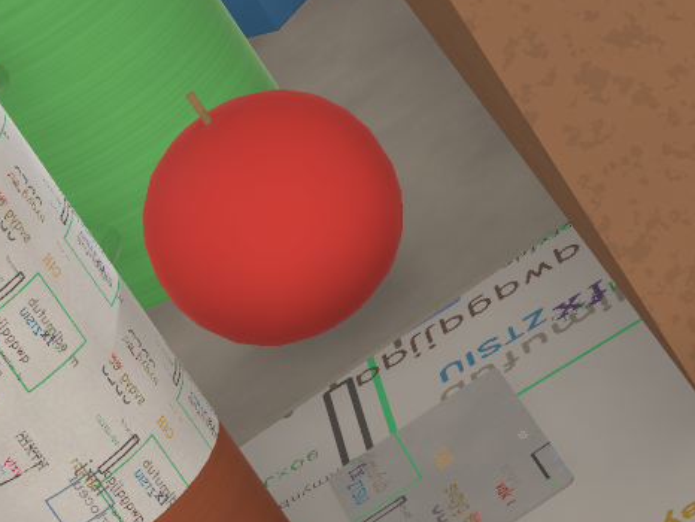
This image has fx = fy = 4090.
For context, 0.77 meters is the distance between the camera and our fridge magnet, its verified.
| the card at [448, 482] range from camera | 1.041 meters. |
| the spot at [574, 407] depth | 1.038 meters. |
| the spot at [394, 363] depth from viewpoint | 1.124 meters. |
